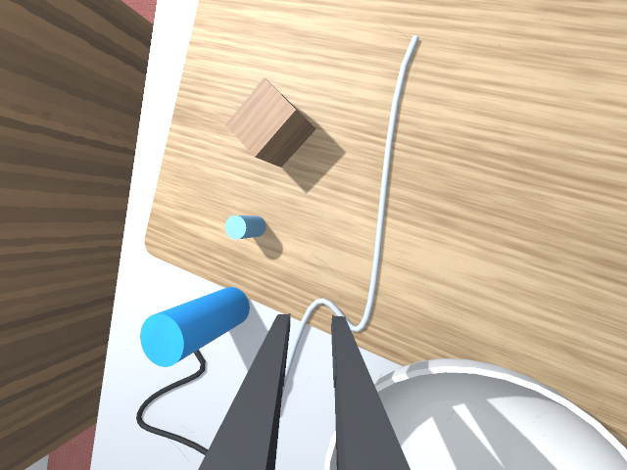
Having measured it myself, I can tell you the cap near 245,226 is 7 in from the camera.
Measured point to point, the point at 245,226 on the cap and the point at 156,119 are 5 in apart.
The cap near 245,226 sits 7 in from the camera.
